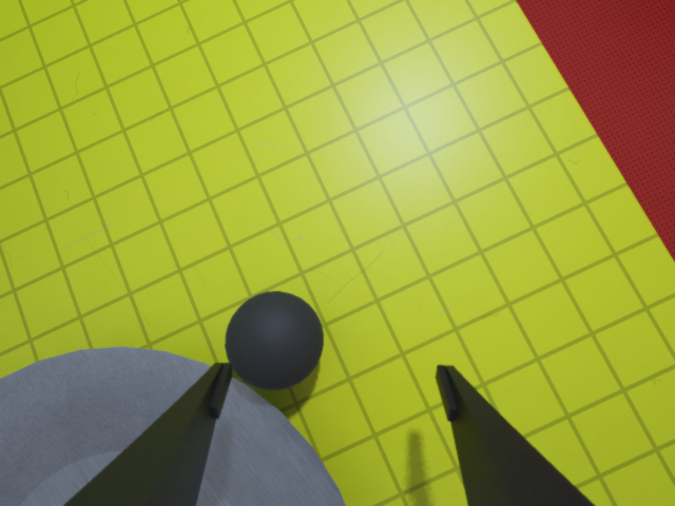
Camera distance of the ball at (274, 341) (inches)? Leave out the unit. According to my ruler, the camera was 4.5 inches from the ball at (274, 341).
4.5
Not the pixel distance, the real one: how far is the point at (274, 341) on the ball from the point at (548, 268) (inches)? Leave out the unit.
3.6
